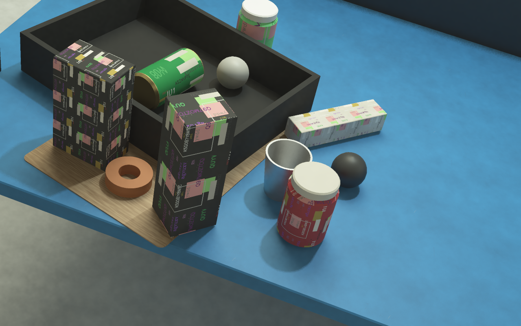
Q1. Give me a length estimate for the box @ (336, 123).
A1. About 184 millimeters

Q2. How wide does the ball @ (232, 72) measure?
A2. About 55 millimeters

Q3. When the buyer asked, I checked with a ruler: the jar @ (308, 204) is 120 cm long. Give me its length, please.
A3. 120 cm can't be right. It looks like about 122 millimeters.

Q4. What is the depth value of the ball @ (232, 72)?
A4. About 1318 millimeters

